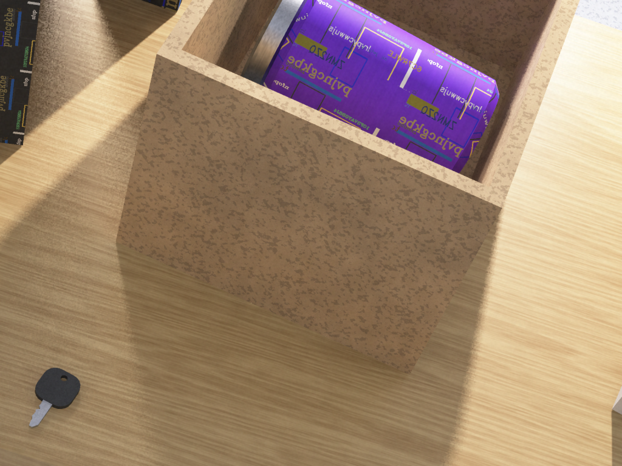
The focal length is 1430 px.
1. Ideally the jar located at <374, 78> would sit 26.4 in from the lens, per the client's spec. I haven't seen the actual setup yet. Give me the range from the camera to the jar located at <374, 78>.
33.7 in
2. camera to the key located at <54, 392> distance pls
32.1 in
